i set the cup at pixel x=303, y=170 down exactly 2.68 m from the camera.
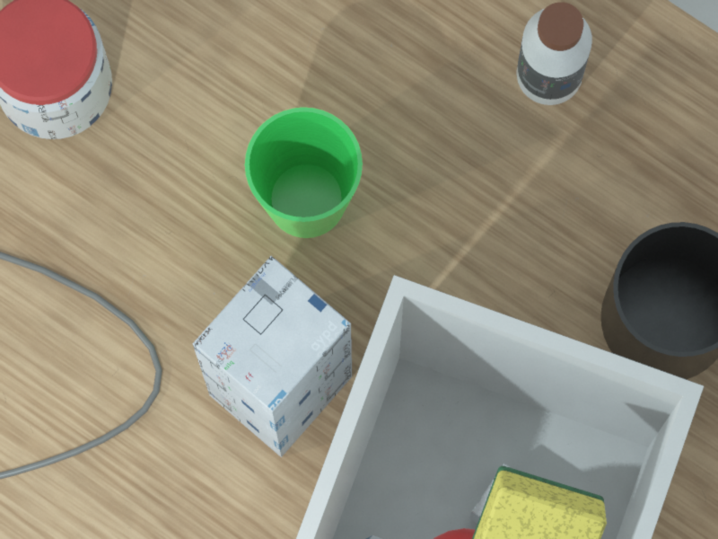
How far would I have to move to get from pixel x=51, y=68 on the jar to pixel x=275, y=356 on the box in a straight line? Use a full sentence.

The segment joining pixel x=51, y=68 on the jar and pixel x=275, y=356 on the box has a length of 0.38 m.

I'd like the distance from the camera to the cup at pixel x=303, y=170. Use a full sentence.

The cup at pixel x=303, y=170 has a depth from the camera of 2.68 m.

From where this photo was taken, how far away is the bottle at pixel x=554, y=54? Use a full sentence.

The camera sees the bottle at pixel x=554, y=54 at a depth of 2.57 m.

